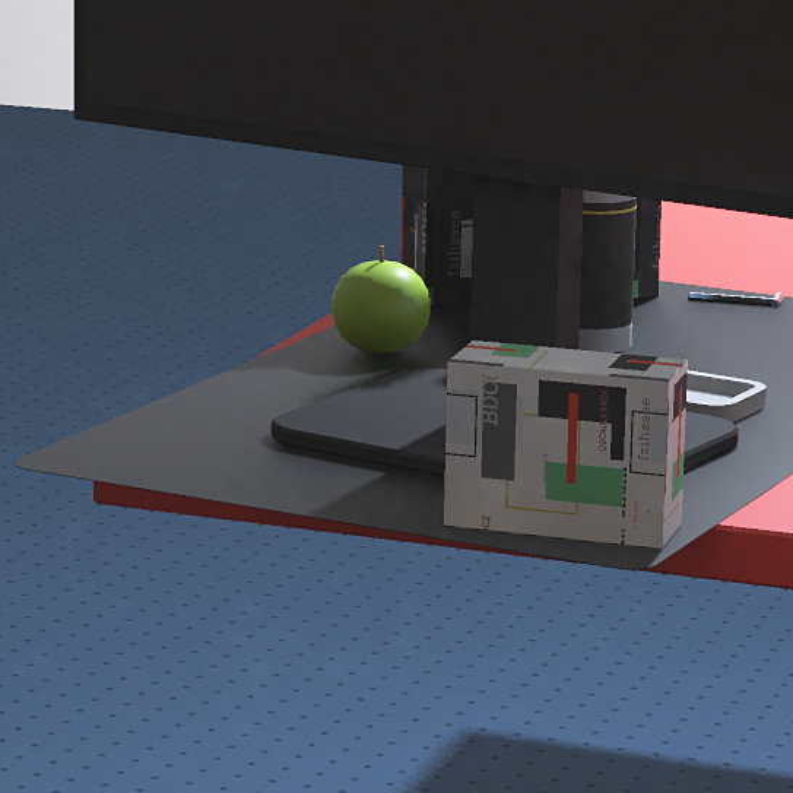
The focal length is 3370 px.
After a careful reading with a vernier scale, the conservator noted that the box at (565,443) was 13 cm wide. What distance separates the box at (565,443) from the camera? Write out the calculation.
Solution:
Physical size = 13.0 cm, as given
Endpoints: (445, 433), (682, 455)
Size in the image = sqrt((682 - 445)**2 + (455 - 433)**2) = 238 px
Distance = focal length * physical size / size in the image = 3370 * 13.0 / 238 = 184.1 cm
